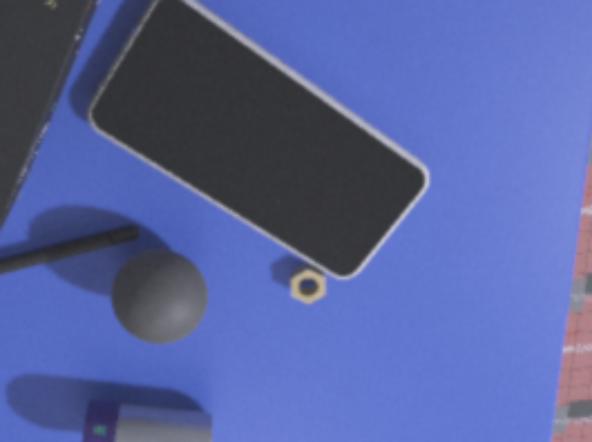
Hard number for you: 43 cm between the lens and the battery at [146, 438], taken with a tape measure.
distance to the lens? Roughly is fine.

43 cm

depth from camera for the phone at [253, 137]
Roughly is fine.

About 39 cm

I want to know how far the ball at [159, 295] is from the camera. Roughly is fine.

About 39 cm

